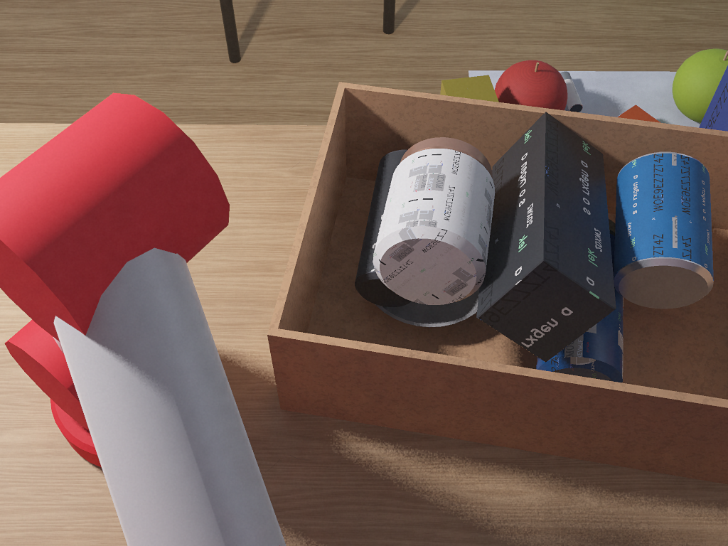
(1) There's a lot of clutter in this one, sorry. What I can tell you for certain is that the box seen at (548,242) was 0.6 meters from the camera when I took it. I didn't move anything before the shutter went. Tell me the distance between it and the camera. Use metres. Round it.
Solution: 0.6 meters
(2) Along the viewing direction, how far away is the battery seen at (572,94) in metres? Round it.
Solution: 0.92 meters
